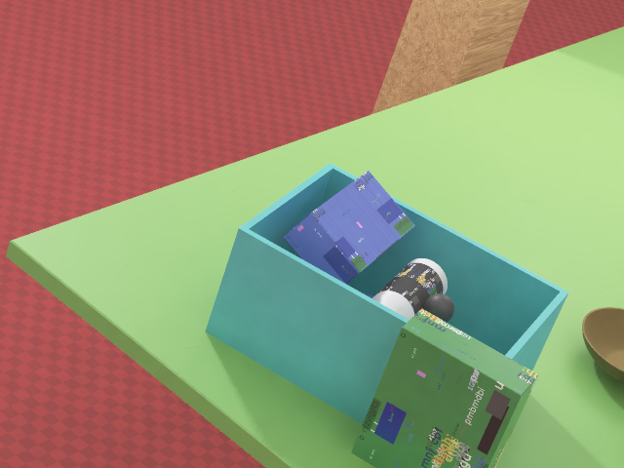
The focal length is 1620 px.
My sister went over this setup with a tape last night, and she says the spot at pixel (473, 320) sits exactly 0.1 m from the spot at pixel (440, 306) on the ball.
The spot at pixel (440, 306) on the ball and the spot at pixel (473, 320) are 0.1 m apart.
